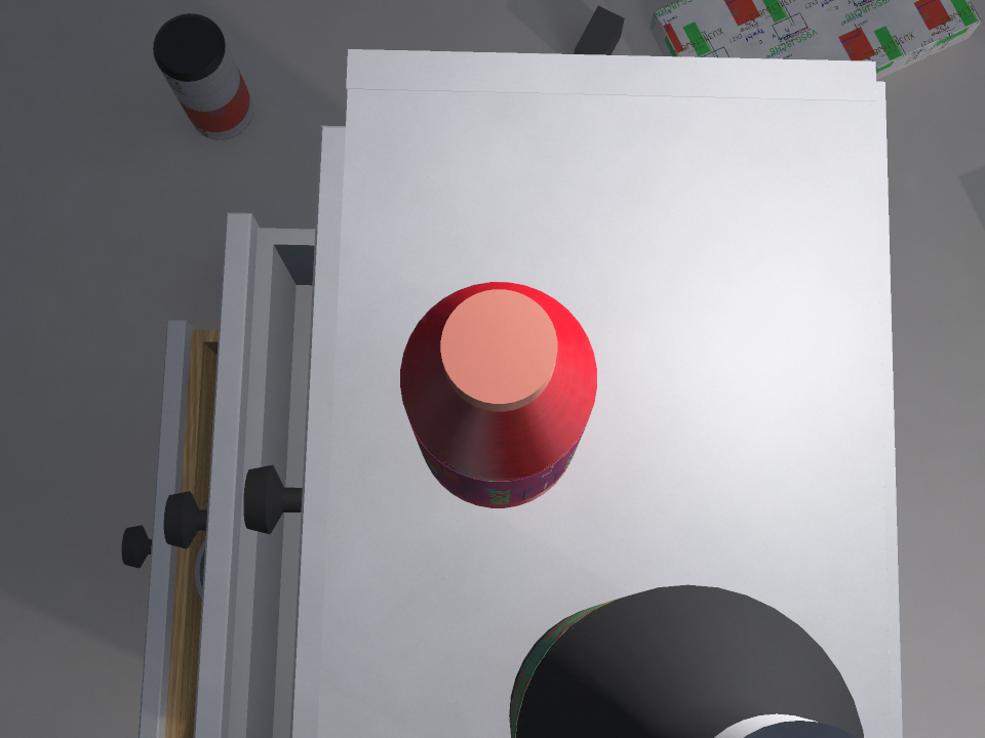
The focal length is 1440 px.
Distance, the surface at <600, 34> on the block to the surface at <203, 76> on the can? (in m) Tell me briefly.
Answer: Roughly 0.321 meters in a straight line.
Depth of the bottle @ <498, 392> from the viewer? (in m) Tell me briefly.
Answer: Close to 0.365 meters.
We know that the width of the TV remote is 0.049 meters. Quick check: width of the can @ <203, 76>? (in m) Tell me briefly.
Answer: roughly 0.051 meters
